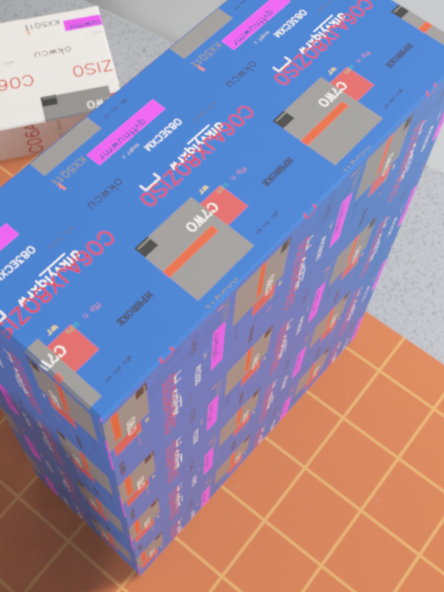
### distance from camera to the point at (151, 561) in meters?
0.394 m.

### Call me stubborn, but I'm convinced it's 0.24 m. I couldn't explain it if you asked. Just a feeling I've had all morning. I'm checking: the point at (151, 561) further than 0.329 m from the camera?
Yes.

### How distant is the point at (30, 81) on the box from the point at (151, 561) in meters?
0.261 m.

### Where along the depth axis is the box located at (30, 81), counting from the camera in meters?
0.484 m.

